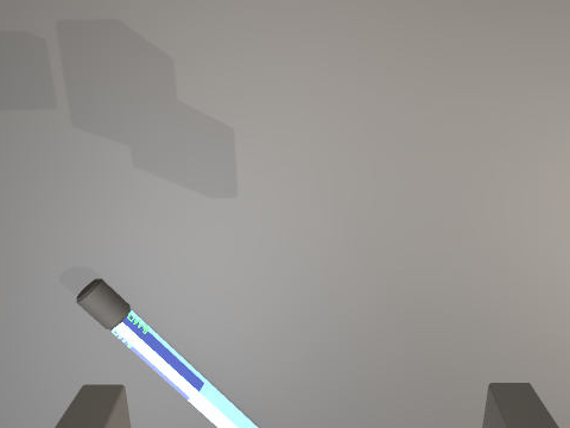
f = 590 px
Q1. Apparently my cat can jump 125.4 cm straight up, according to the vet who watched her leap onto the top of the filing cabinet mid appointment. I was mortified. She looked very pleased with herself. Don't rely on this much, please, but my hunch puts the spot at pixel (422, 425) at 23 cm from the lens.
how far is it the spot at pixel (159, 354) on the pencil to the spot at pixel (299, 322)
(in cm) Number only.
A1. 4.9

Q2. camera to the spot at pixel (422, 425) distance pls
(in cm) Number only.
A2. 22.5

